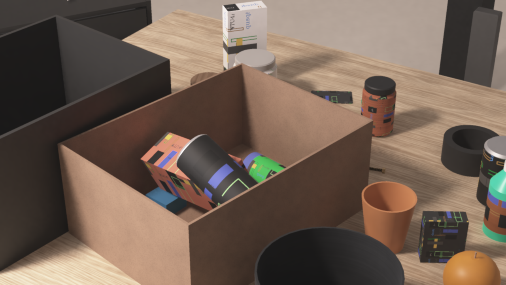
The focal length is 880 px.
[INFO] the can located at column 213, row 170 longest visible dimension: 0.11m
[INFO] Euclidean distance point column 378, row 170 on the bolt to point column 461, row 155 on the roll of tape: 0.15m
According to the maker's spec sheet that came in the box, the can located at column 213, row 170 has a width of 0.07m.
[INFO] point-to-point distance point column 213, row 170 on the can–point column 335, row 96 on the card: 0.69m
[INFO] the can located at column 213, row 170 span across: 0.07m
